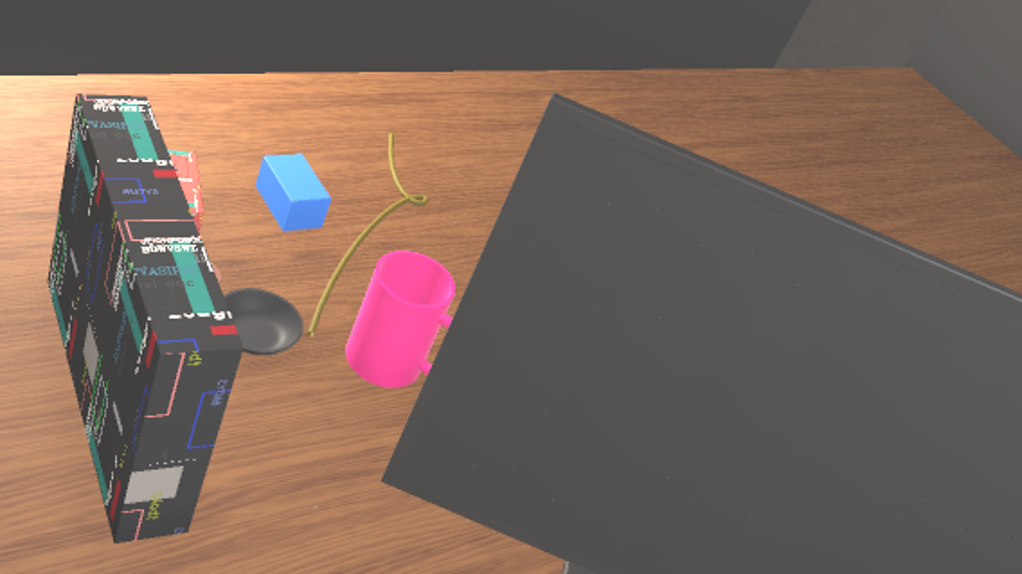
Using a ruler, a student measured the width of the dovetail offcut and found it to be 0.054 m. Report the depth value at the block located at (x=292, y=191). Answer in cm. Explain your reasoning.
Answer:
Physical size ~ 5.4 cm
Endpoints: (268, 206), (316, 178)
Size in pixels = sqrt((316 - 268)**2 + (206 - 178)**2) = 56 px
Focal length ~ 1180 px
Depth = focal length * physical size / size in pixels = 1180 * 5.4 / 56 = 113.8 cm
